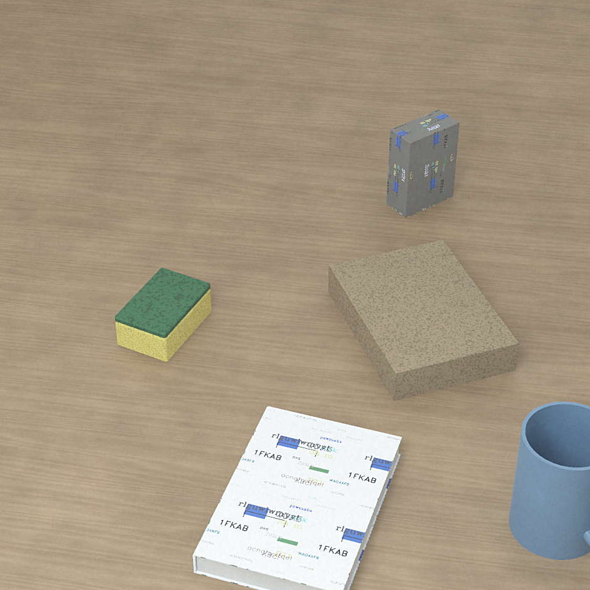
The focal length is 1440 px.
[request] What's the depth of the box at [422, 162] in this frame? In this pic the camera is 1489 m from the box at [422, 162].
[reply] Roughly 1489 mm. The 1489 m figure must have the wrong number or unit.
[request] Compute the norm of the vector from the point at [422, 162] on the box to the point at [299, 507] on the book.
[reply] 462 mm
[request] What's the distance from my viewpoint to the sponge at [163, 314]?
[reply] 1341 mm
